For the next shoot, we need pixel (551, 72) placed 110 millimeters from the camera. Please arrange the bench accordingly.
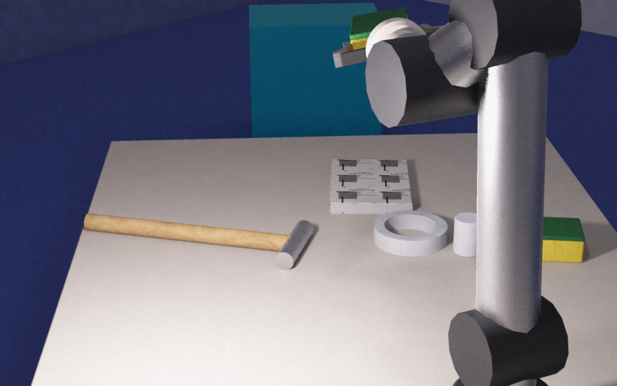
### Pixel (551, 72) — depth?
4443 millimeters

